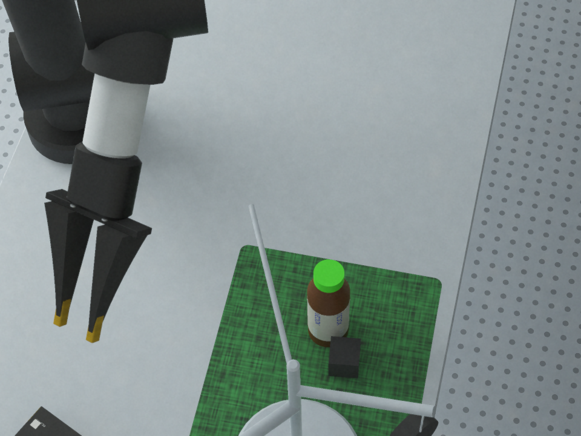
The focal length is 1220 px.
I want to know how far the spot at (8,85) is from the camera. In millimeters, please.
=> Roughly 2232 millimetres.
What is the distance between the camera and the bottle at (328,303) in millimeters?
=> 1201 millimetres.
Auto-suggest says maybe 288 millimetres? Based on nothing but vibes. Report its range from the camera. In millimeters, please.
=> Somewhere near 1201 millimetres.
